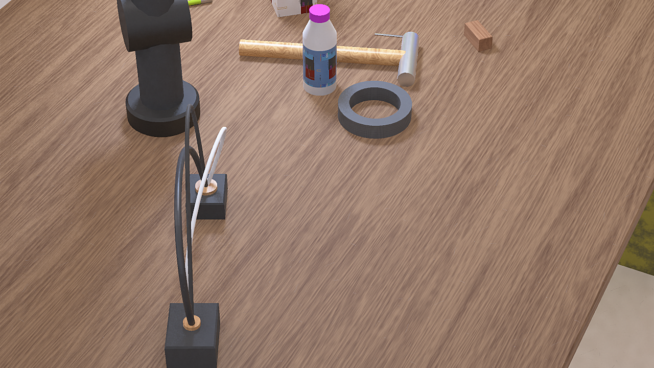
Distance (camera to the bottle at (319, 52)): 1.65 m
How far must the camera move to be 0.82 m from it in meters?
That comes to 0.83 m.
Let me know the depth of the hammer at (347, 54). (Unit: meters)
1.73 m from the camera.
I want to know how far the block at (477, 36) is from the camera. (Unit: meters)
1.76 m from the camera.
